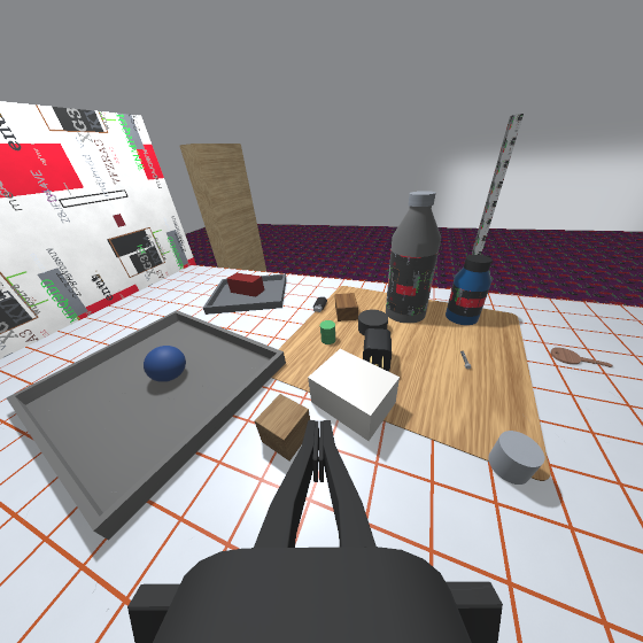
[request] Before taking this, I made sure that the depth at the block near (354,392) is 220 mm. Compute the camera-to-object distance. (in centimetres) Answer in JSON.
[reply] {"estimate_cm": 22}
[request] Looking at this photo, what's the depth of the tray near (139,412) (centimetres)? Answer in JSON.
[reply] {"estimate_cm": 25.9}
